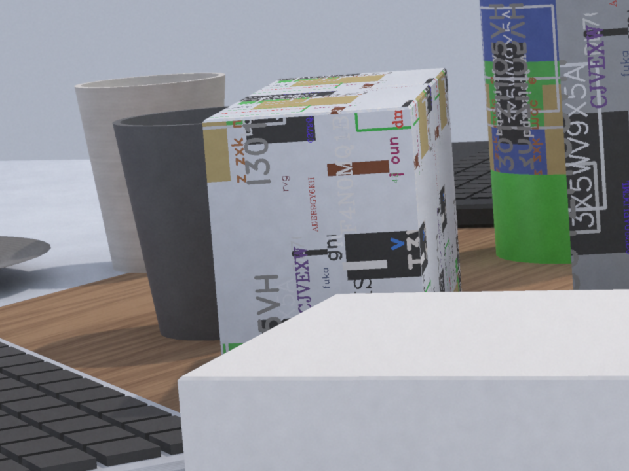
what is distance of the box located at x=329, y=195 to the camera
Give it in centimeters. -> 69.5
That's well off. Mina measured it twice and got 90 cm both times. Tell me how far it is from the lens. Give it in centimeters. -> 90
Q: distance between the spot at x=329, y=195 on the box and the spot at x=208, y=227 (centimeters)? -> 23.2
